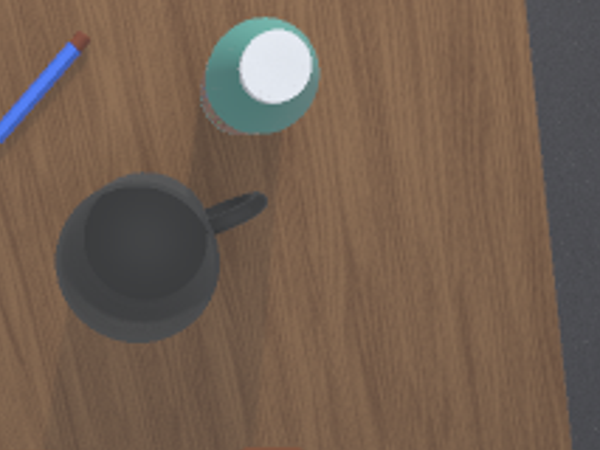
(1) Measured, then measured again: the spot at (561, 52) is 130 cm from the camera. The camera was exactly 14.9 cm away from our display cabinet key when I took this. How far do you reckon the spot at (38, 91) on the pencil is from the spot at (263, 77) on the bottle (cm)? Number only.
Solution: 20.5
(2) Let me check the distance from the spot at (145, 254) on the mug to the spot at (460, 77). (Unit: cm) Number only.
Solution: 23.1
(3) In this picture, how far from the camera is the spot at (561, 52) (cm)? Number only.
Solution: 130
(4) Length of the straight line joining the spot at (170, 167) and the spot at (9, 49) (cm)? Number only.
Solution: 12.9
